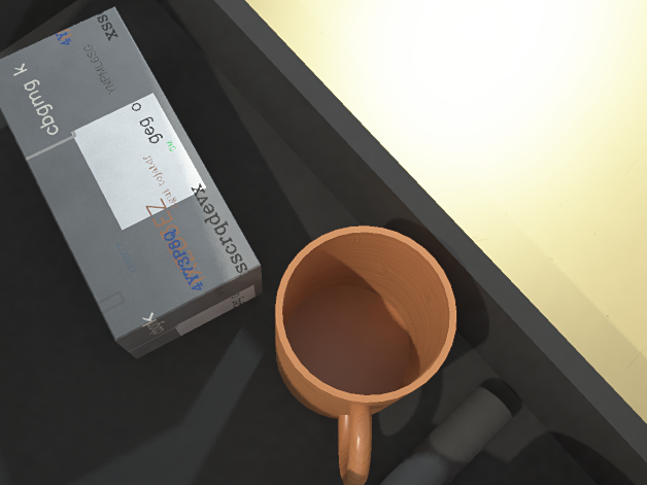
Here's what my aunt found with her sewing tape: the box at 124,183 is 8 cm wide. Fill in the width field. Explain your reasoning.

Physical size ≈ 8.0 cm (from the question)
So the width is 8.0 cm.
